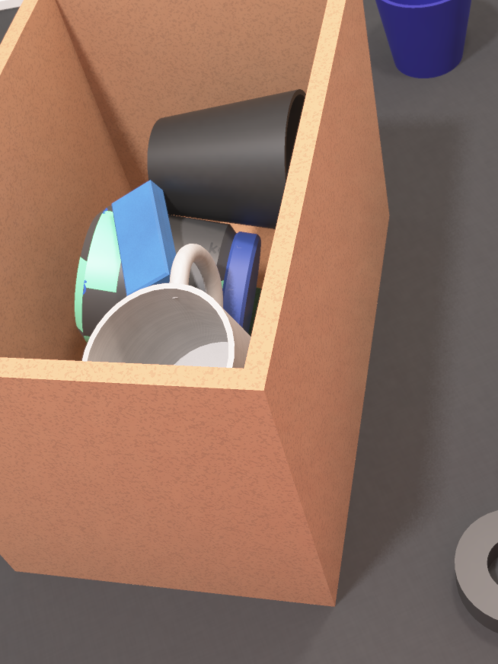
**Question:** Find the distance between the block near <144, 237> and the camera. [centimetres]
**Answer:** 55.5 centimetres

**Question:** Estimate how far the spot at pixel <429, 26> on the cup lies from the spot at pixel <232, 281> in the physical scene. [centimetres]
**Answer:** 32 centimetres

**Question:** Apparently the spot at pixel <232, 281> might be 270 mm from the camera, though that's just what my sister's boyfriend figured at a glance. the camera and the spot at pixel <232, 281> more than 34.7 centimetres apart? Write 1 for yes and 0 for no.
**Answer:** 1

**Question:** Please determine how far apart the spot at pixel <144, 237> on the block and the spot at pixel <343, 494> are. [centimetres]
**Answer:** 18.6 centimetres

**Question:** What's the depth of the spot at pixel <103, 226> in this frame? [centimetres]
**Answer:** 58.3 centimetres

